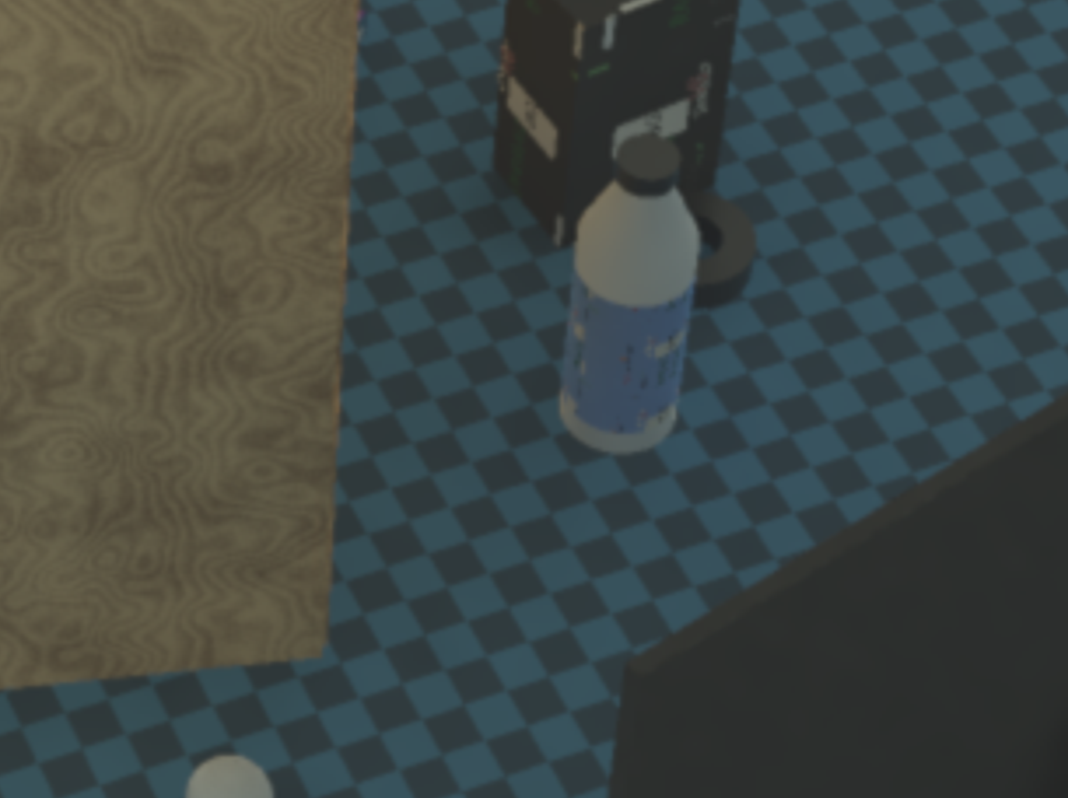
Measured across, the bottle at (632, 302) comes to 0.06 m.
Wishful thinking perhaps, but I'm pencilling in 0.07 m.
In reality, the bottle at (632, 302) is 0.06 m wide.
